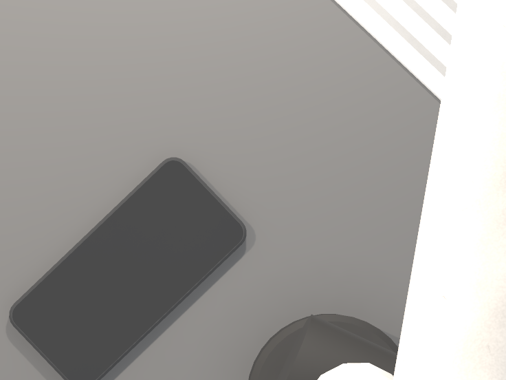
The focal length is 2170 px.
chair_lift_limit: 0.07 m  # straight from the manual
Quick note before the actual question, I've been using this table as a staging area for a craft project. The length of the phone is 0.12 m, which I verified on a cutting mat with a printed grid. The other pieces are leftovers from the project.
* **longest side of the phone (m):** 0.12
